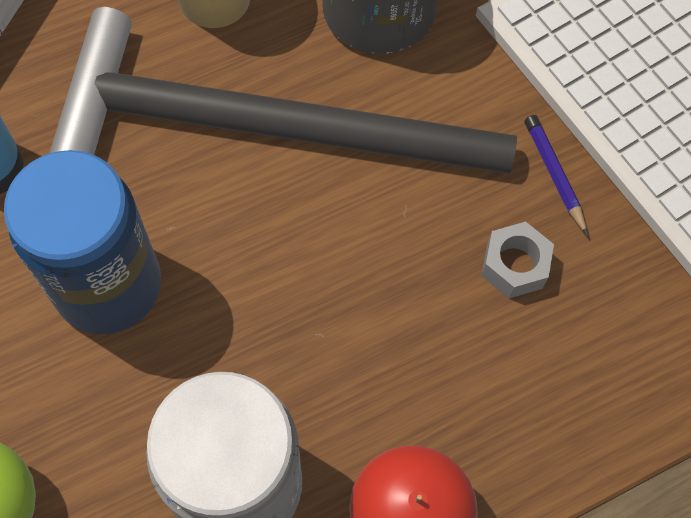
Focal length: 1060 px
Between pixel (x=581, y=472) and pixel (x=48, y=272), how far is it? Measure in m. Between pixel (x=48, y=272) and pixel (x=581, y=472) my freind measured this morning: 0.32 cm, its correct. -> I think there's been a mix-up: it looks like 0.322 m, not 0.32 cm.
